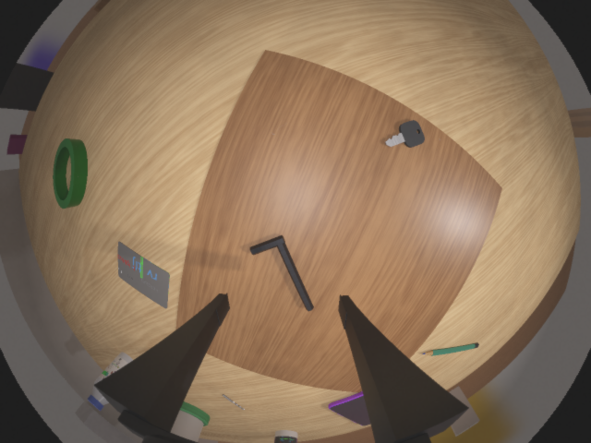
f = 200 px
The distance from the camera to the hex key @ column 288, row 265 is 0.16 metres.
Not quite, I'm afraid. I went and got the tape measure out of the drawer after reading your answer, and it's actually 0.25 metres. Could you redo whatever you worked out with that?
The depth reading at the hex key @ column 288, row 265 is 0.25 metres.
